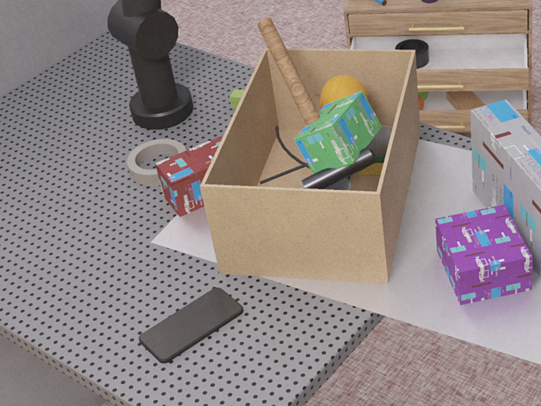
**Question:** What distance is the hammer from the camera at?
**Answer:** approx. 1.56 m

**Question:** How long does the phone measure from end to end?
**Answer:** approx. 0.14 m

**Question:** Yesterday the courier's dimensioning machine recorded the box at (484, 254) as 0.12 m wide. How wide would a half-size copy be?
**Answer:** 0.06 m

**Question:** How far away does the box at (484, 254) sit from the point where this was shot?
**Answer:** approx. 1.4 m

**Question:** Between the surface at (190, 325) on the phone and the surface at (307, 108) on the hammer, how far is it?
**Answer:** approx. 0.35 m

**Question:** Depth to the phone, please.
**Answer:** approx. 1.42 m

